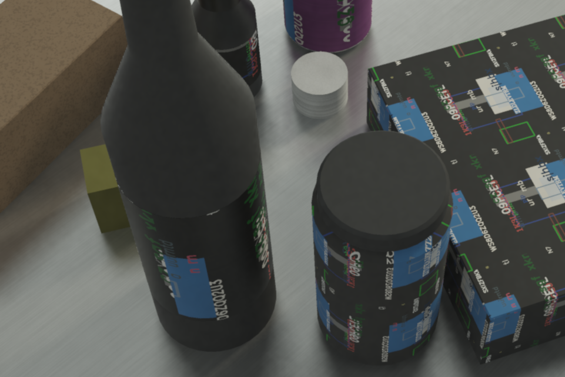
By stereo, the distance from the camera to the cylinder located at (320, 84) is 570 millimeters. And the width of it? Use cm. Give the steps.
Distance = 57.0 cm (as stated)
Endpoints: (291, 85), (347, 85)
Size in the image = 347 − 291 = 56 px
Focal length ≈ 1080 px
Actual size = distance × size in the image ÷ focal length = 57.0 × 56 ÷ 1080 = 3.0 cm
